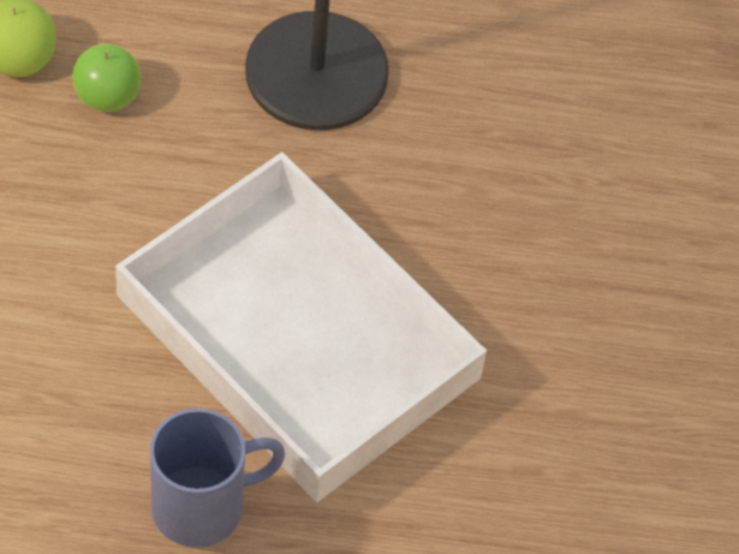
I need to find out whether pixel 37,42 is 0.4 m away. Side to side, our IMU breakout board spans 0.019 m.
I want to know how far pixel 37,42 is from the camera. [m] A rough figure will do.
2.3 m
